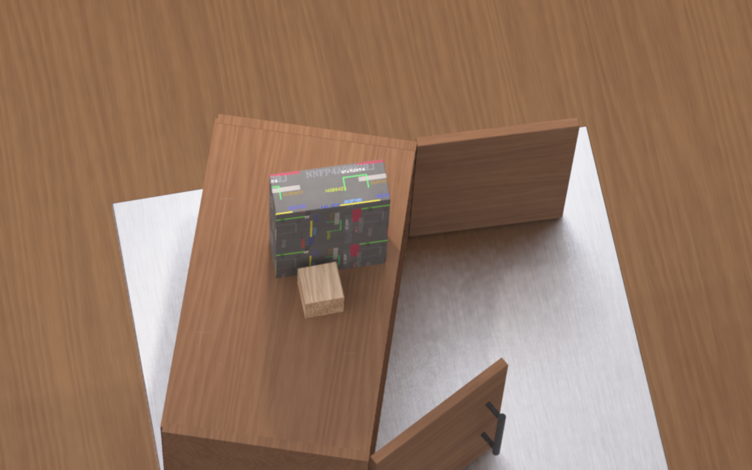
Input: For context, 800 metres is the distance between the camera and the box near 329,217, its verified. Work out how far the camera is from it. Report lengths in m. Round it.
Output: I think there's been a mix-up: it looks like 4.5 metres, not 800 metres.
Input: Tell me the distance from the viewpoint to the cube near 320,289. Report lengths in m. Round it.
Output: Approximately 4.6 metres.
